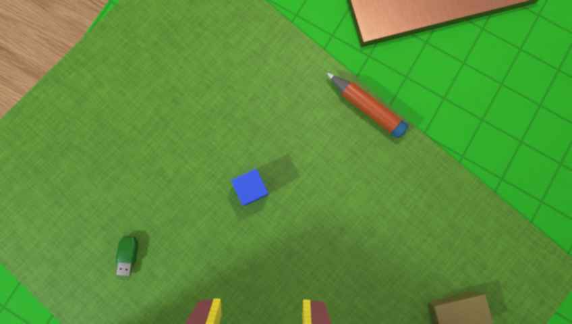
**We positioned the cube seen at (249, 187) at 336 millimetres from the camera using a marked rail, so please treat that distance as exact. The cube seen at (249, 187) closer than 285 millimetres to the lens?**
No

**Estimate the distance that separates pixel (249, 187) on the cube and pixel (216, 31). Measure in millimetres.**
167 millimetres

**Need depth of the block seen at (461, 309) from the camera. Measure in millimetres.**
331 millimetres

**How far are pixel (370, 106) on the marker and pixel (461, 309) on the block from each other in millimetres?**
200 millimetres

